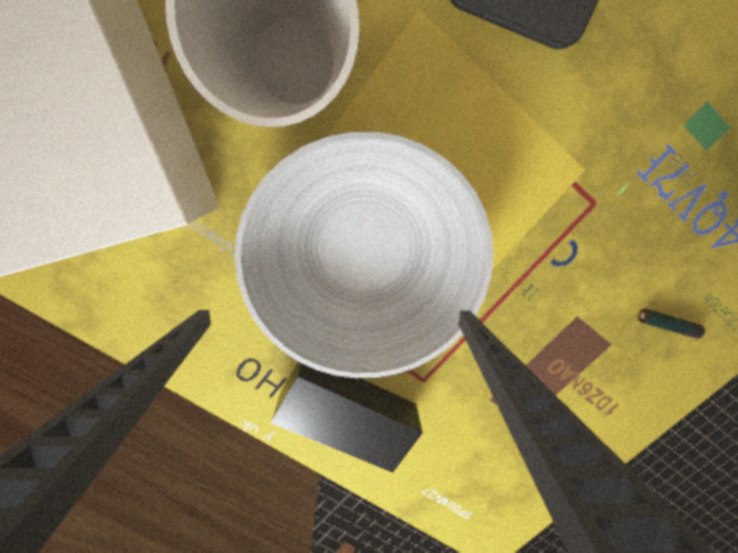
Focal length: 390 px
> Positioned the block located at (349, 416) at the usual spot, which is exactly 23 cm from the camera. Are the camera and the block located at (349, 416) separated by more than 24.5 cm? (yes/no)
no
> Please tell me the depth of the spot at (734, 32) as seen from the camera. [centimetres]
roughly 19.2 cm
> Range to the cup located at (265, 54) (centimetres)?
roughly 18.6 cm
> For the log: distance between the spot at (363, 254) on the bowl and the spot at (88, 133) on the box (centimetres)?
roughly 13.5 cm
